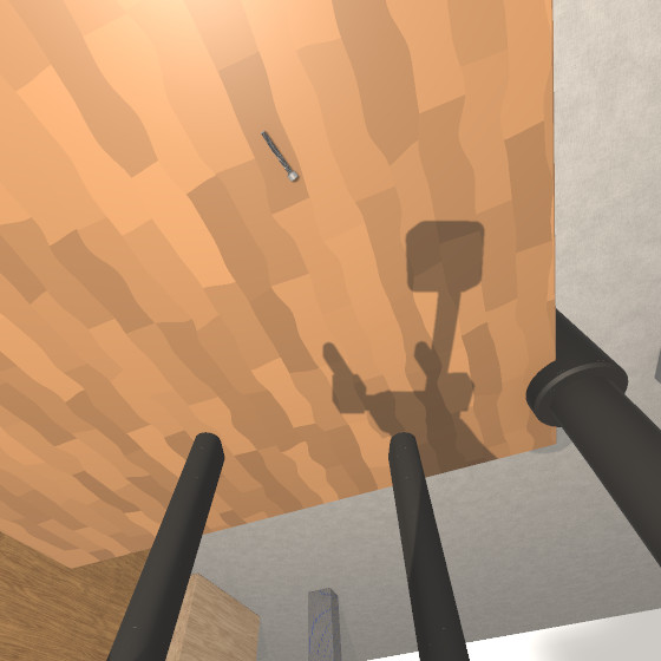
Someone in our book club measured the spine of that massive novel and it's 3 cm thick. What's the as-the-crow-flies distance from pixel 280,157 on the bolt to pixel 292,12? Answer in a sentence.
It's about 7.2 cm.
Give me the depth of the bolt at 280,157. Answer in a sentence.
I'd estimate 23.2 cm.
